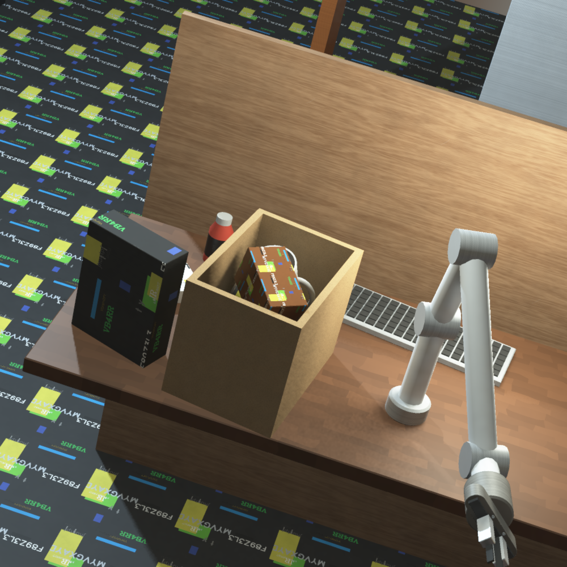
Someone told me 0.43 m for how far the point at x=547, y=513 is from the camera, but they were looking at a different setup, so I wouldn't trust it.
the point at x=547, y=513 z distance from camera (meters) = 2.2
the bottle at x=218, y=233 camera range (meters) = 2.56
